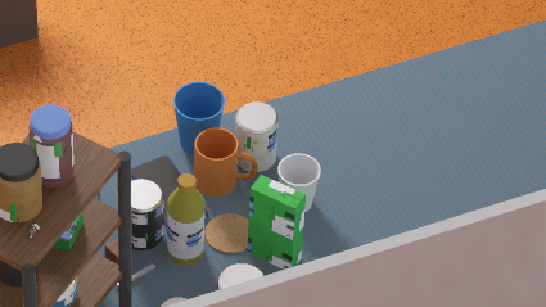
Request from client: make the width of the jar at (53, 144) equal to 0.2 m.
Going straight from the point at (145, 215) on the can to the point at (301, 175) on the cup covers 0.31 m.
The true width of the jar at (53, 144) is 0.06 m.
